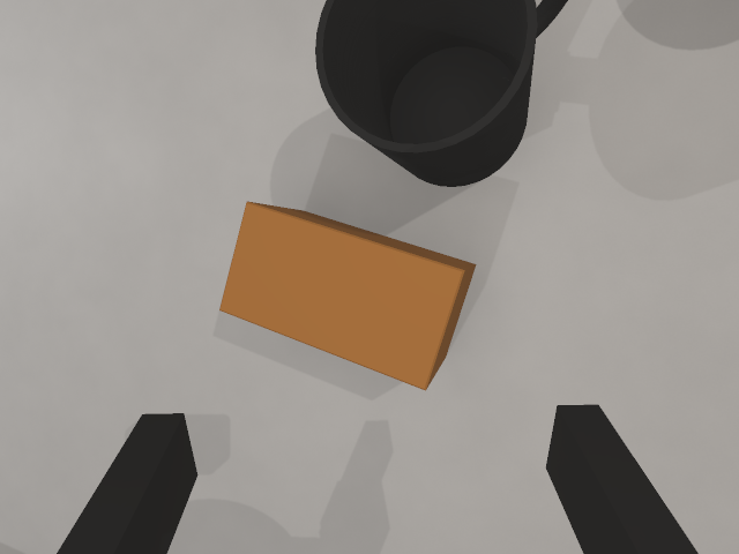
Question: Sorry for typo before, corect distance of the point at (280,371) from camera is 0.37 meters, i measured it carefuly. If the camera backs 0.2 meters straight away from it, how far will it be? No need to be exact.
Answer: That would be 0.57 meters.

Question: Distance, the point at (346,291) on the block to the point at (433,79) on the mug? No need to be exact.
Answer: It comes to 0.16 meters.

